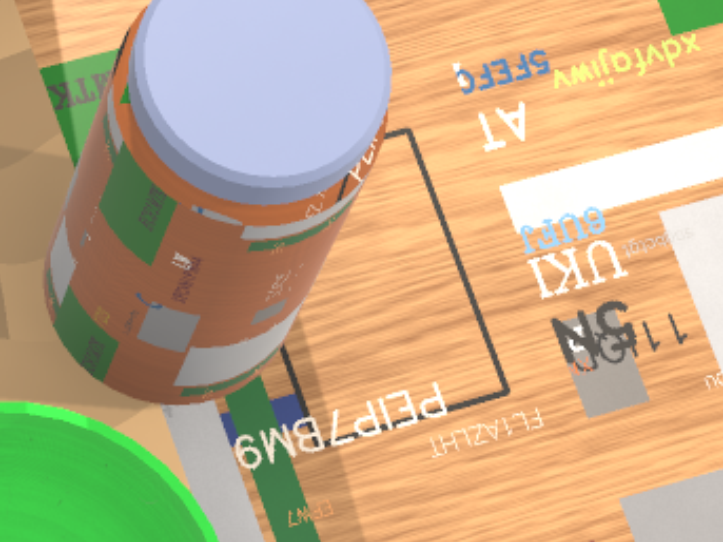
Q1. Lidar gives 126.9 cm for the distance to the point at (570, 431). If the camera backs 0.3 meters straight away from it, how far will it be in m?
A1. 1.569 meters

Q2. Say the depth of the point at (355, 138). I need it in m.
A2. 1.124 meters

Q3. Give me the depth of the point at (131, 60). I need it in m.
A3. 1.128 meters

